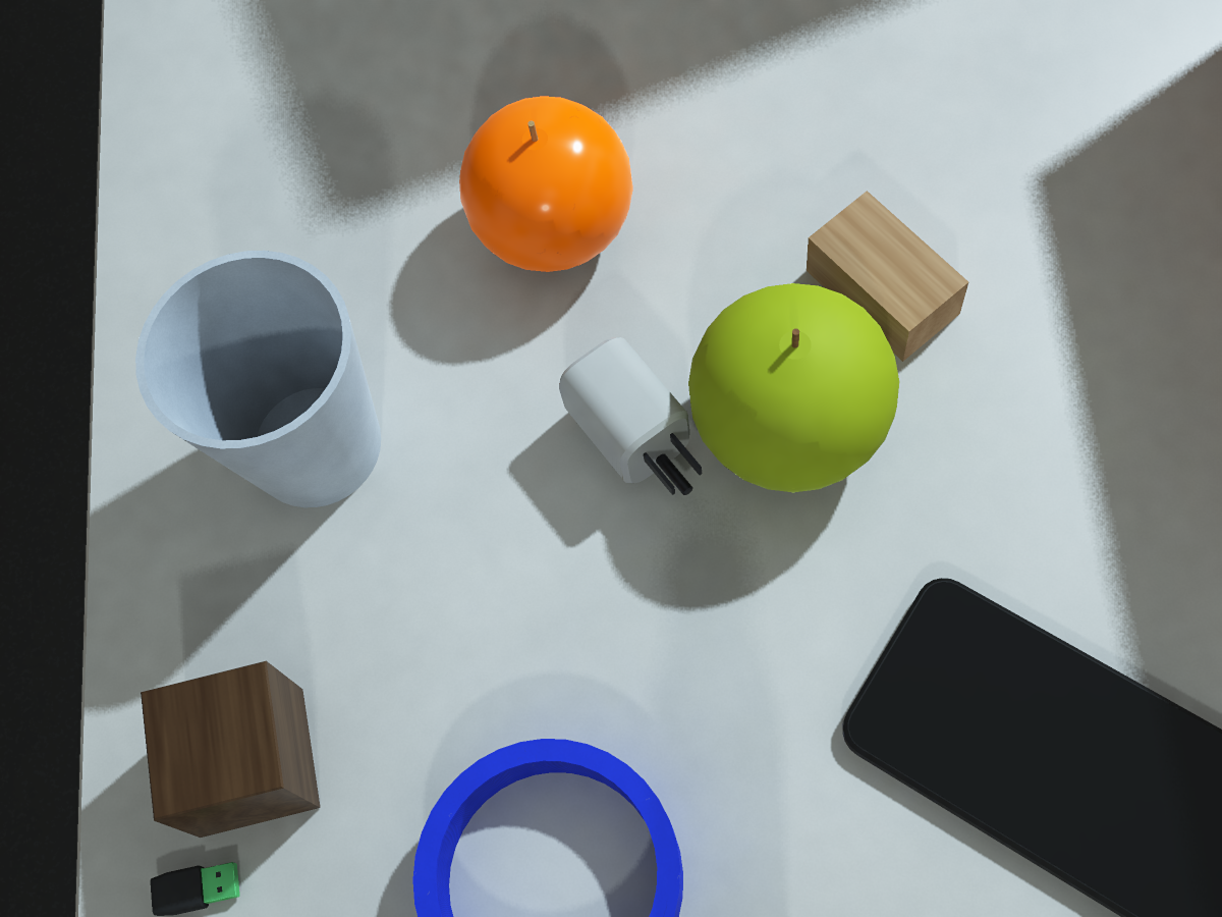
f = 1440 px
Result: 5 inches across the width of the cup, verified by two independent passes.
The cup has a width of 5 inches.
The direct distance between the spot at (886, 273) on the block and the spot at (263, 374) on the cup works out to 13 inches.
